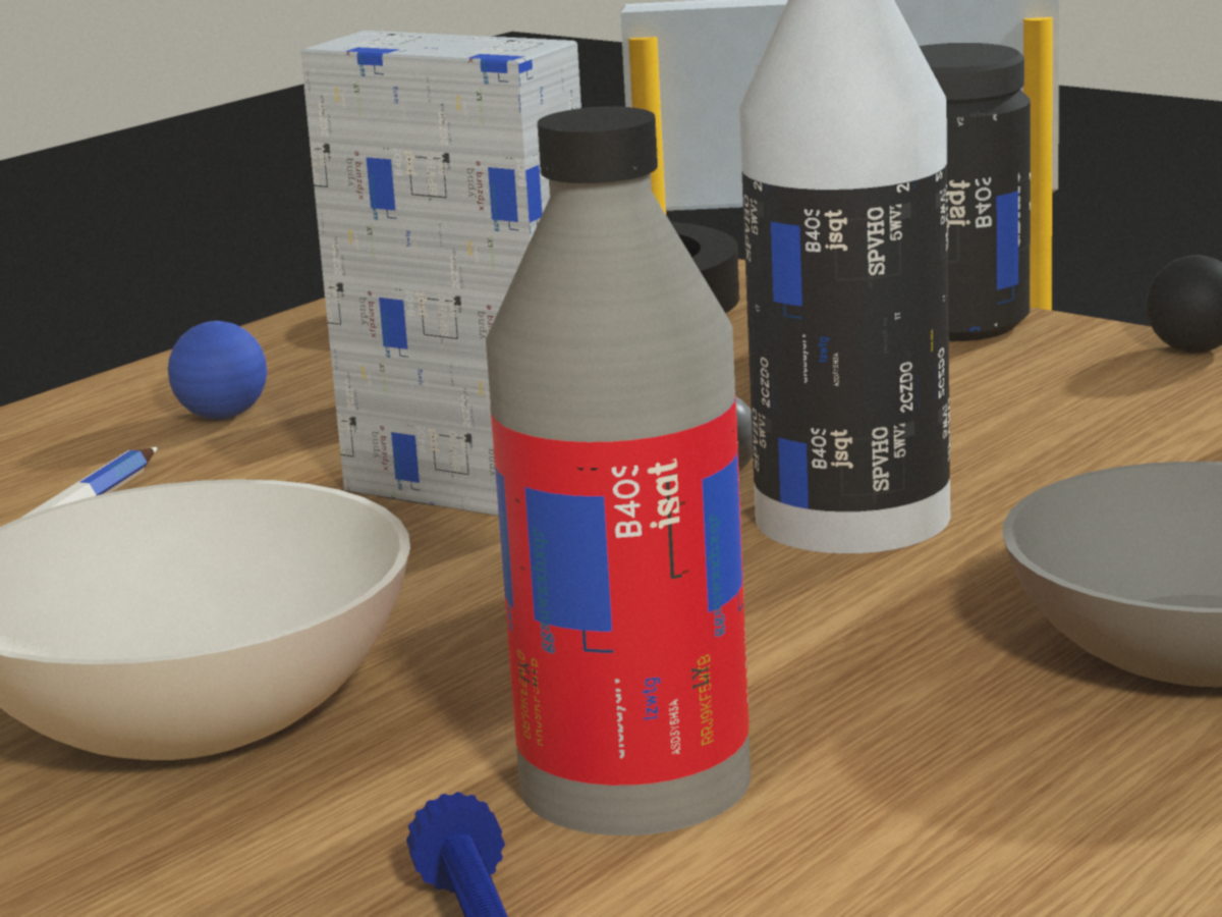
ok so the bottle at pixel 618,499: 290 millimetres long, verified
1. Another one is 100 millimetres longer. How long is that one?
It works out to 390 millimetres.
